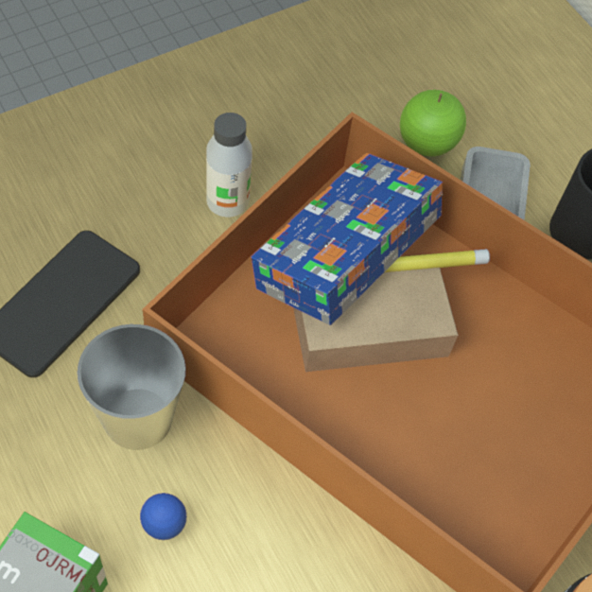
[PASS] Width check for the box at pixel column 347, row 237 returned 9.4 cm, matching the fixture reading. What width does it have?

9.4 cm

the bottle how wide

About 4.2 cm

